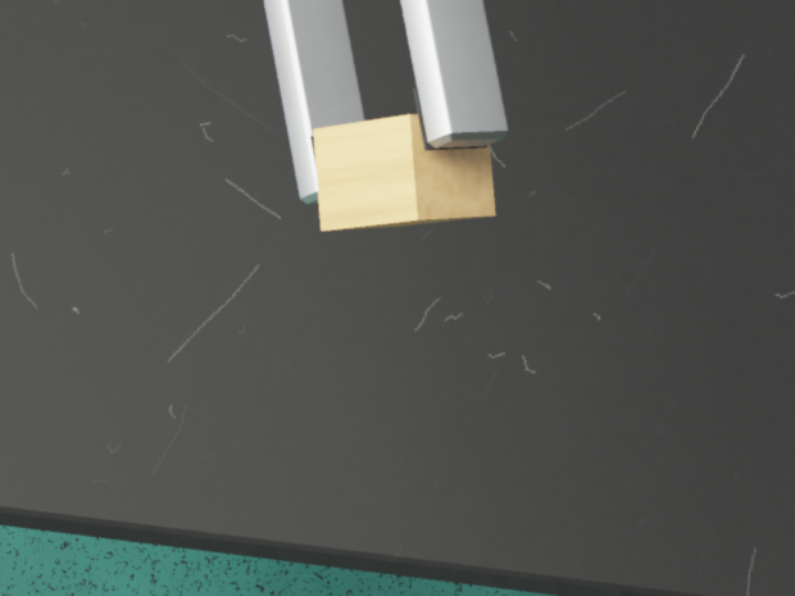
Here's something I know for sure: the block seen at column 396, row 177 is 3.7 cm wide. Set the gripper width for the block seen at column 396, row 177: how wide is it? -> 3.7 cm wide.
